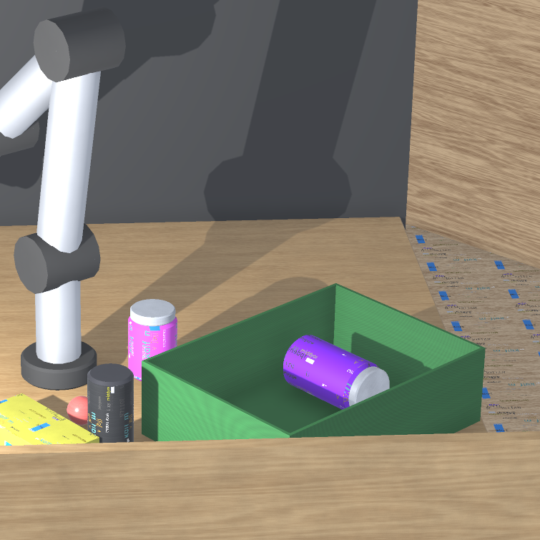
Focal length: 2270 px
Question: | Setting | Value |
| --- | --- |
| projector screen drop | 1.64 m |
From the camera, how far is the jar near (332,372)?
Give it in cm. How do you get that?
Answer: Real size ≈ 8.0 cm
Opposite edges: (324, 400), (346, 350)
Size in the image = √((346 - 324)² + (400 - 350)²) = 55 px
Distance = focal length · real size / size in the image = 2270 · 8.0 / 55 = 330.2 cm
